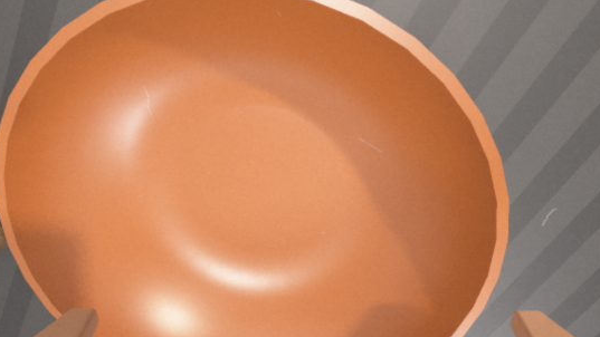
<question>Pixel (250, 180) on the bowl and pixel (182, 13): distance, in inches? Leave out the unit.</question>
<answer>2.6</answer>
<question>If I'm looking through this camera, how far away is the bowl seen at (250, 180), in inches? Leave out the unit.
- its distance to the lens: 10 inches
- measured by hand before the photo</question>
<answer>10</answer>
